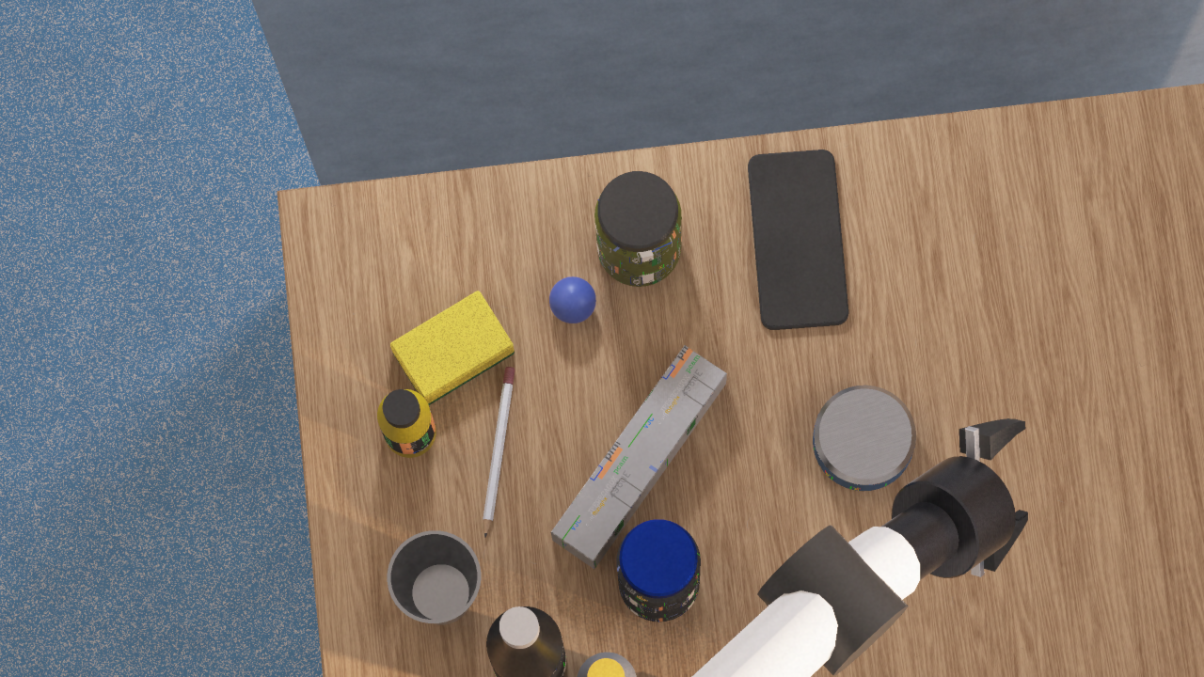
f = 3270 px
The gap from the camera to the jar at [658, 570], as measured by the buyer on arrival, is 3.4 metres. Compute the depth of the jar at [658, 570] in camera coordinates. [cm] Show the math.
Depth ≈ 340.0 cm, as given
Answer: 340.0 cm
